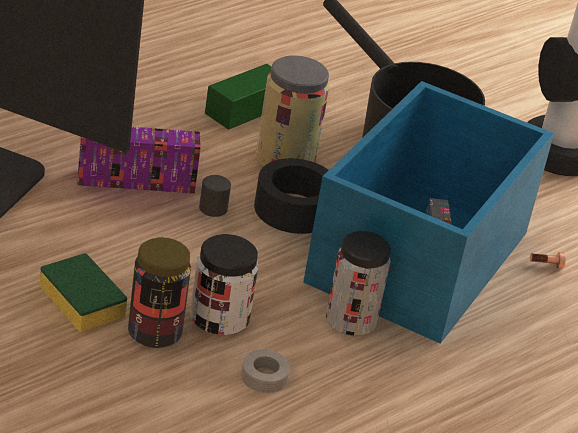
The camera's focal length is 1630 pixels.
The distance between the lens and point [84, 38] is 2m.
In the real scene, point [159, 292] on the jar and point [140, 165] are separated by 0.3m, point to point.
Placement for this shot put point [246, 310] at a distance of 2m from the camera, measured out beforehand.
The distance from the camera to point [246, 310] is 2m.
